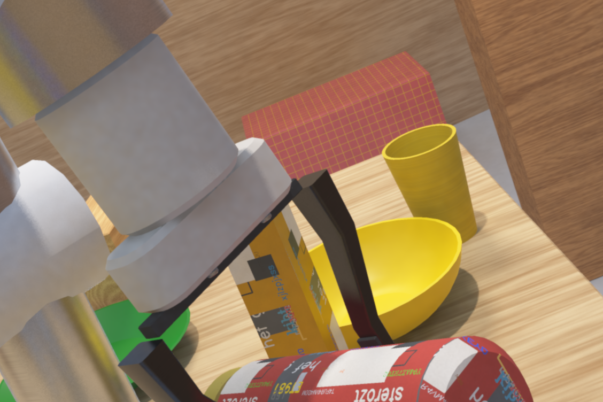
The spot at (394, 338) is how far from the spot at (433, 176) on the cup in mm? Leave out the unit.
161
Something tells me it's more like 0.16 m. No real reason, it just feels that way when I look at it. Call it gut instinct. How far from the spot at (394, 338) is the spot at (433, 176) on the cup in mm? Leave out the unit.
161
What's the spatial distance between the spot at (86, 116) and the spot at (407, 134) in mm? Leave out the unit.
588
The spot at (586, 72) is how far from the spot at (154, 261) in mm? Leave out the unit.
2142
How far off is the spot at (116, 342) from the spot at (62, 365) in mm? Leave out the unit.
304
